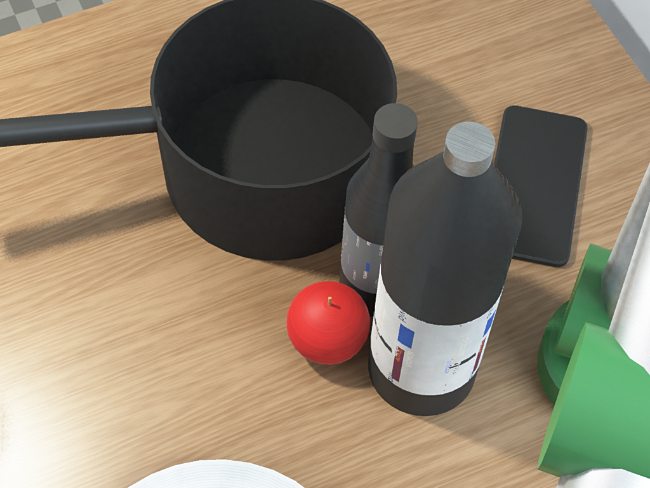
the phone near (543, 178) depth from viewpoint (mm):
1137
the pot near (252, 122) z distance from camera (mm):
1164
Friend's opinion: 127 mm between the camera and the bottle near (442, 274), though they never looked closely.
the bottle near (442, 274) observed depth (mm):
834
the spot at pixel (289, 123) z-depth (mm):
1165
